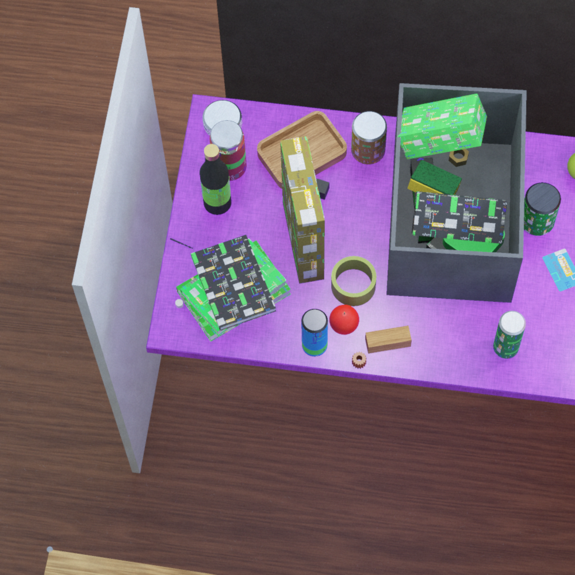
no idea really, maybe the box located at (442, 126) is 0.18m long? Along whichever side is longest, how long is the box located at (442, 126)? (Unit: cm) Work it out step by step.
Depth: about 345.8 cm
Edge pixels: (398, 135), (486, 118)
Apparent span = sqrt((486 - 398)^2 + (135 - 118)^2) = 90 px
Focal length: about 1710 px
Real span = depth * apparent span / focal length = 345.8 * 90 / 1710 = 18.2 cm
